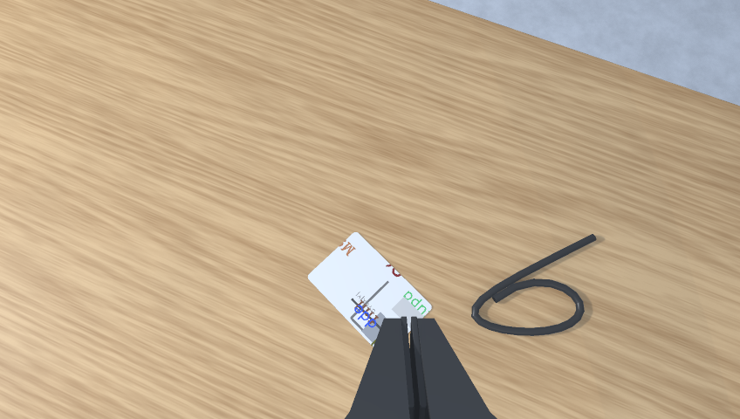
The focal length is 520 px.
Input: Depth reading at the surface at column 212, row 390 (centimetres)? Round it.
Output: roughly 38 cm
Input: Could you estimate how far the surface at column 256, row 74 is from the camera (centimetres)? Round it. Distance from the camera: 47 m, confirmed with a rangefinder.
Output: I think there's been a mix-up: it looks like 47 cm, not 47 m.
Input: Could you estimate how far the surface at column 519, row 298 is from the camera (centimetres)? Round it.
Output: roughly 40 cm
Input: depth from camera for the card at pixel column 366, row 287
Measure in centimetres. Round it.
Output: roughly 40 cm
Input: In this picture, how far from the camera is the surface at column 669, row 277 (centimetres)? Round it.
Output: roughly 41 cm
